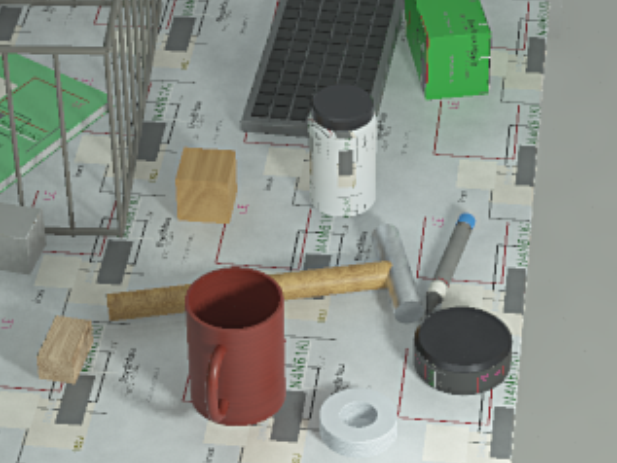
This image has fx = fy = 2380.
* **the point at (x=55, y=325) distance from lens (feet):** 6.8
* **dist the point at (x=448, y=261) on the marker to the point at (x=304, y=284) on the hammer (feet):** 0.4
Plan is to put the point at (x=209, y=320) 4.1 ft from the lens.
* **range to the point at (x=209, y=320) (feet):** 6.7
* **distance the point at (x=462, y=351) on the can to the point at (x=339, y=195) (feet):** 0.8
